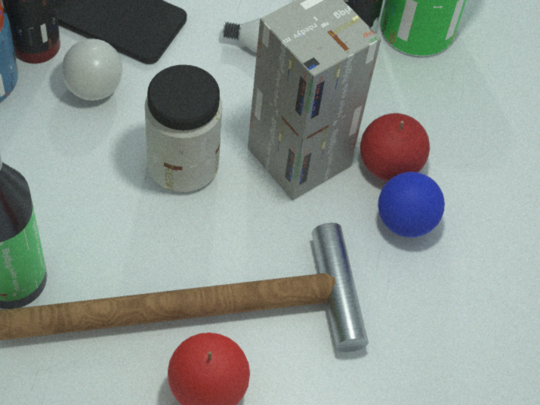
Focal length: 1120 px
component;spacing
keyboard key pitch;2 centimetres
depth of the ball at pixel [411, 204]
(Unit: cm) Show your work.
Real size ~ 5.6 cm
Endpoints: (378, 204), (444, 204)
Apparent size = 444 - 378 = 66 px
Distance = focal length * real size / apparent size = 1120 * 5.6 / 66 = 95.0 cm
